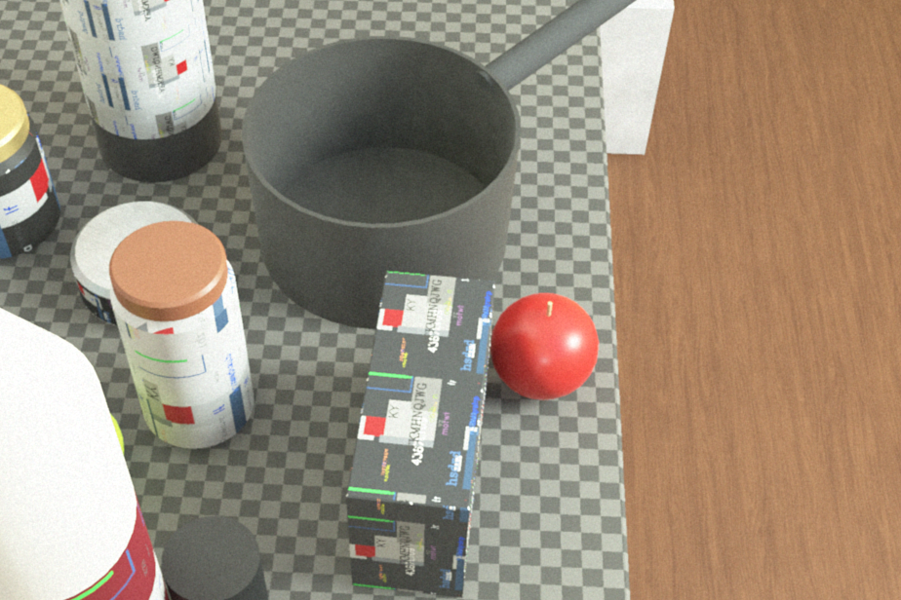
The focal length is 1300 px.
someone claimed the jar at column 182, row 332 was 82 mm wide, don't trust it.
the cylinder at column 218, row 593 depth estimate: 622 mm
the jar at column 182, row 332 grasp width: 64 mm
